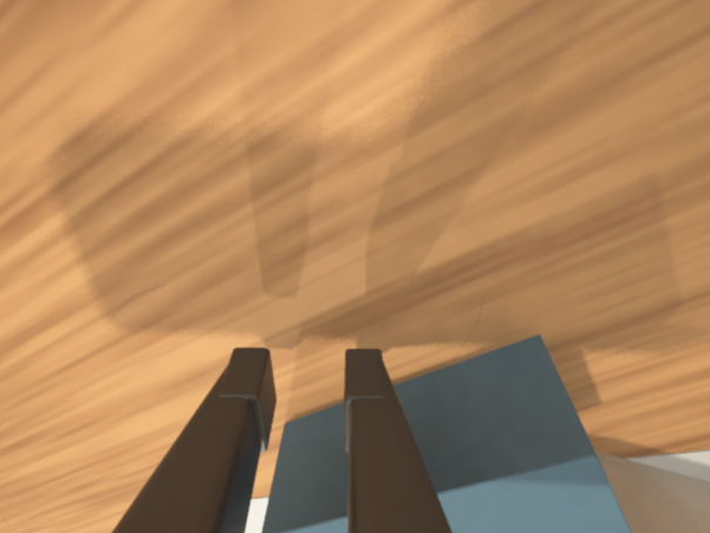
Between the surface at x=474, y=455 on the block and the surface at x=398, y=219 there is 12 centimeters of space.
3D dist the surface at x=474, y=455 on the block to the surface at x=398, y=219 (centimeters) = 12
